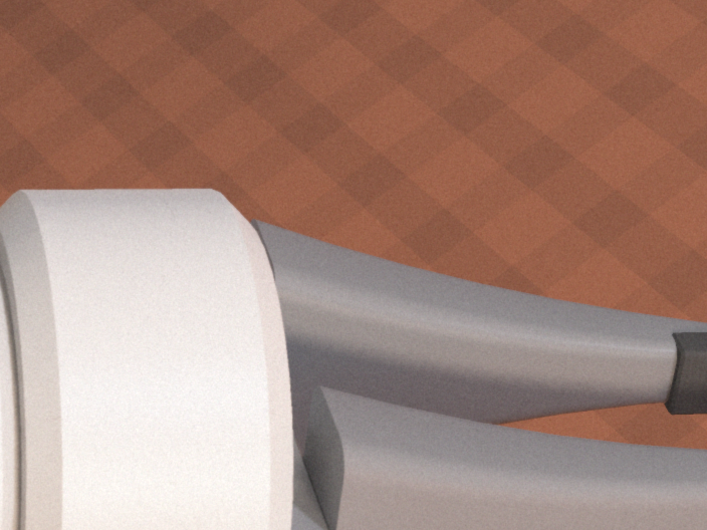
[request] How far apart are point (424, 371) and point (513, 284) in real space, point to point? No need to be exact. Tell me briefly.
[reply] Somewhere around 0.2 m.
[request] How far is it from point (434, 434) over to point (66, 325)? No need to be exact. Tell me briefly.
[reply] Around 0.06 m, point to point.
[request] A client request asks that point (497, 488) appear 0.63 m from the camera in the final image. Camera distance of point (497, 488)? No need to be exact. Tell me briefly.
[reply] Roughly 0.41 m.
